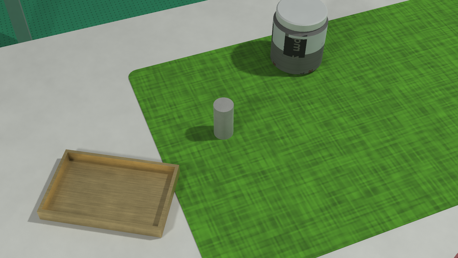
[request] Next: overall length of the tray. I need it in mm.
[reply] 167
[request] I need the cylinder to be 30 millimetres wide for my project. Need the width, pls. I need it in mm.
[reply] 28
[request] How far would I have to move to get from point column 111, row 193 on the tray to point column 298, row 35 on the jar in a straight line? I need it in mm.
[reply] 365
